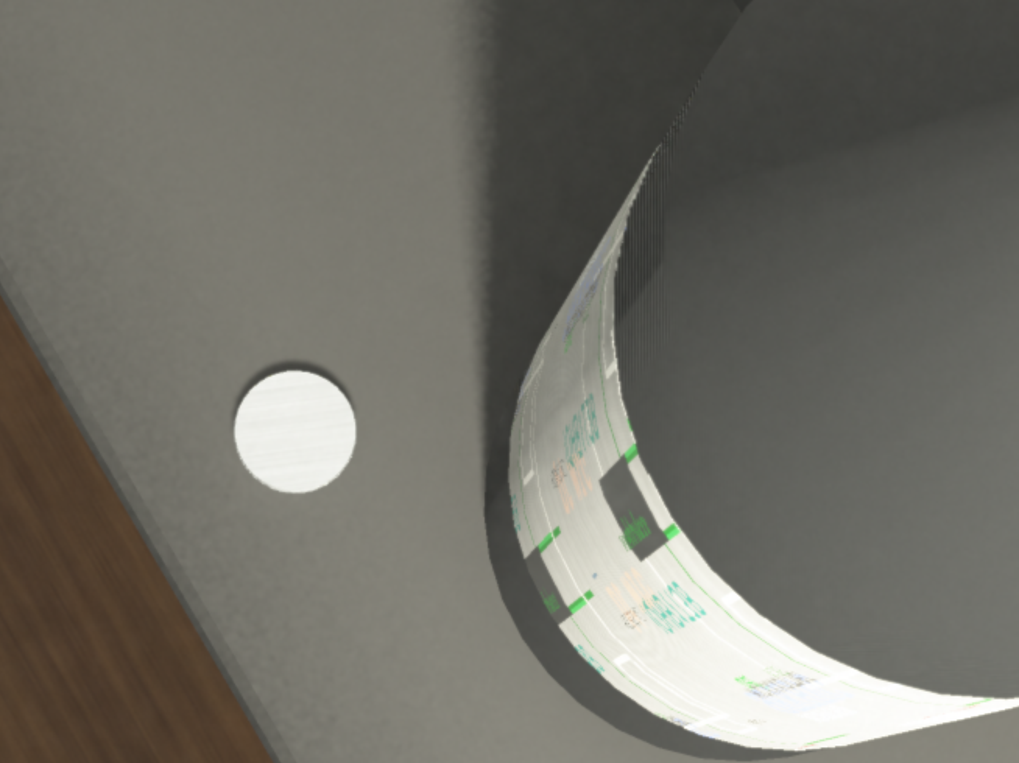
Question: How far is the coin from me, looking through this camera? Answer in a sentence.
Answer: The depth is 45.3 cm.

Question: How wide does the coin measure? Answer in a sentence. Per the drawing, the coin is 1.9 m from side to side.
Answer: That 1.9 m doesn't fit this picture. I'd estimate 1.9 cm.

